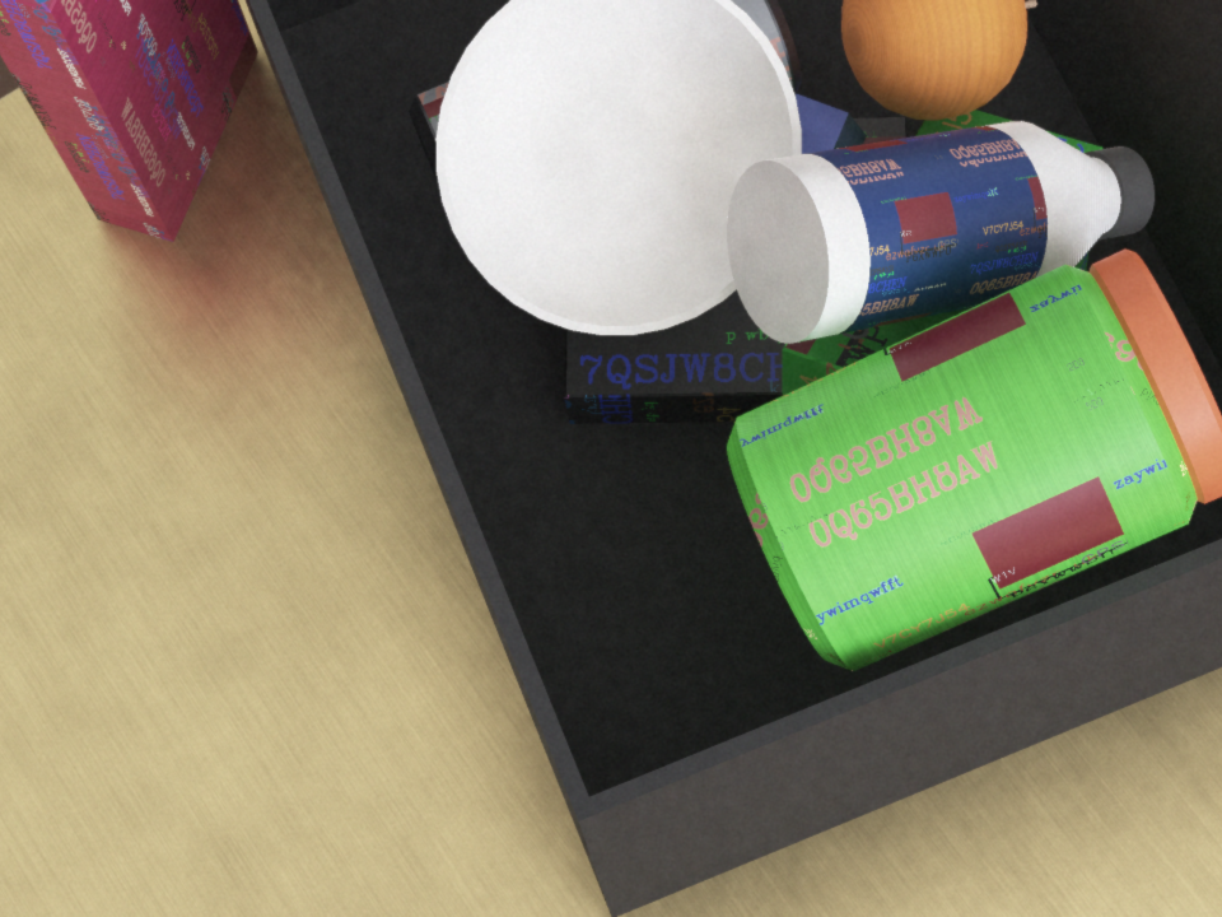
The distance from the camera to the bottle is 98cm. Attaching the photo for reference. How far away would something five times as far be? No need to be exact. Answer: 490cm.
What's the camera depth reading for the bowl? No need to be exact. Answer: 110cm.
